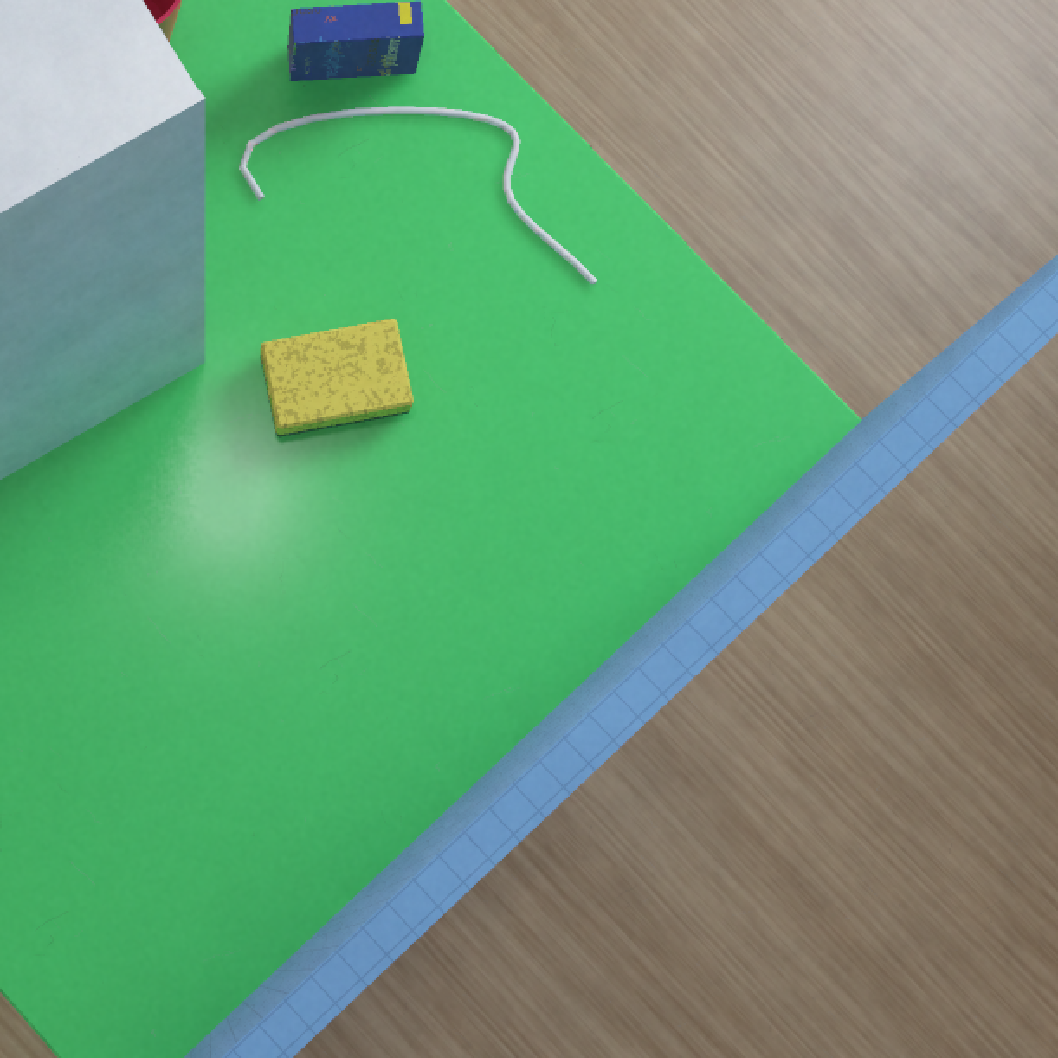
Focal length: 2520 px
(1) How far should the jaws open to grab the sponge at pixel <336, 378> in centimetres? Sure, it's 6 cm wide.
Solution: 6
